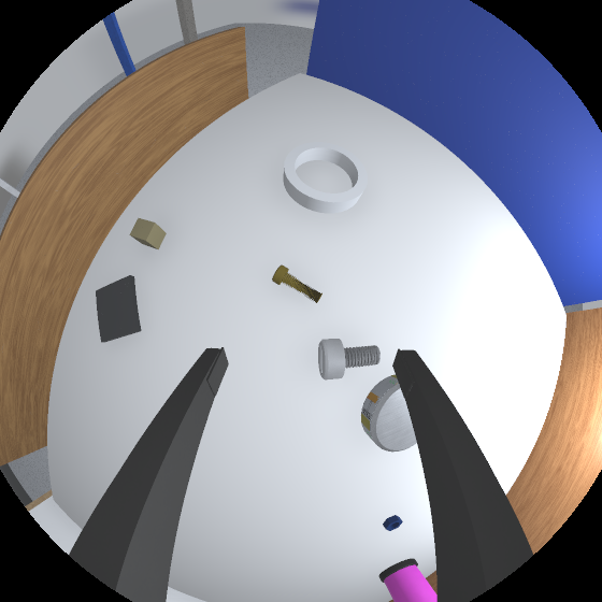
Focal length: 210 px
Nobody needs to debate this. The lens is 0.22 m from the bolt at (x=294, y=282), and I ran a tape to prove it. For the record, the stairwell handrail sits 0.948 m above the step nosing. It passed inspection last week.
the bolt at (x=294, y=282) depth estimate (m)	0.22
